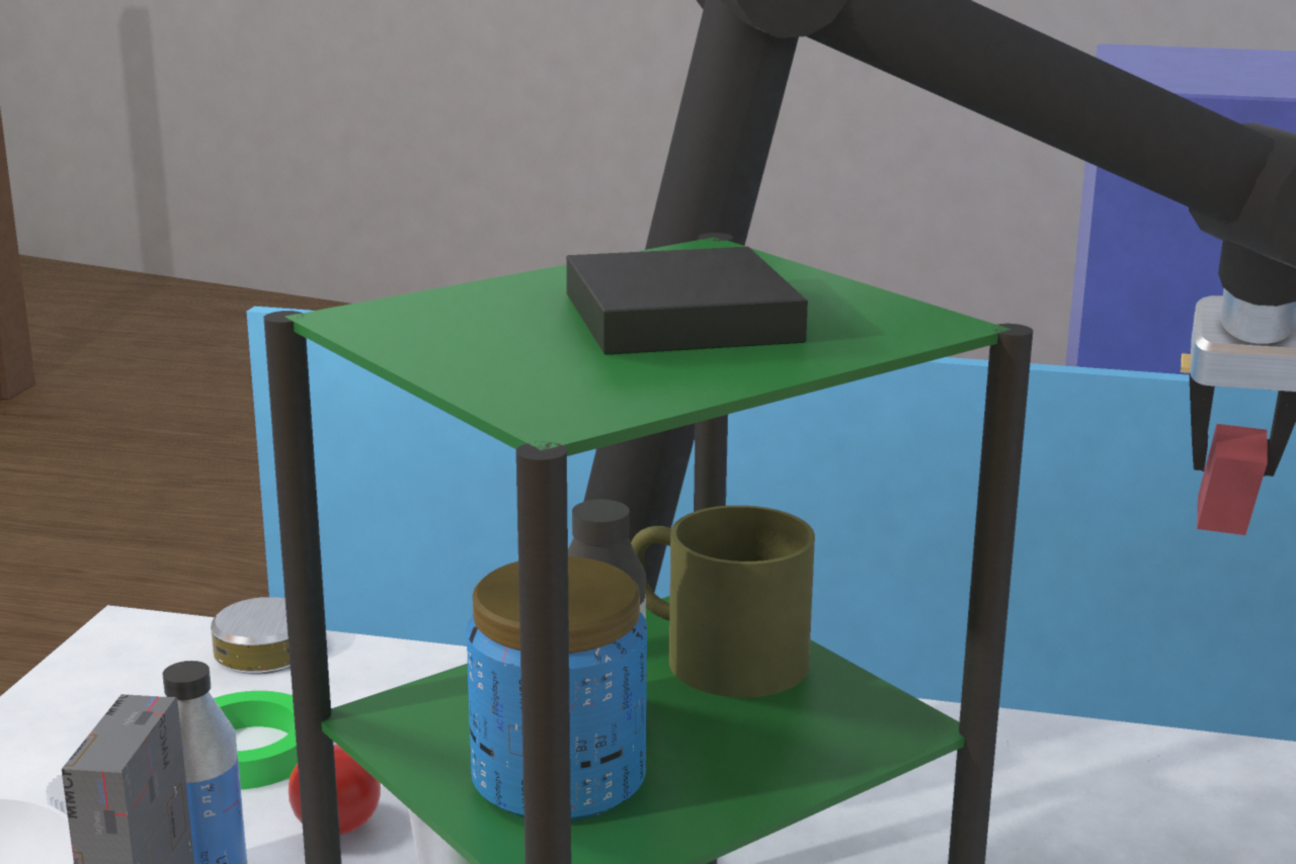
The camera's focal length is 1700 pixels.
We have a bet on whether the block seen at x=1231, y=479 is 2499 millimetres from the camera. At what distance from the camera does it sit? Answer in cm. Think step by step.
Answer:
True size ≈ 4.3 cm
Edges: (1203, 471), (1259, 486)
Size in the image = √((1259 - 1203)² + (486 - 471)²) = 58 px
Distance from the camera = focal length · true size / size in the image = 1700 · 4.3 / 58 = 126.0 cm
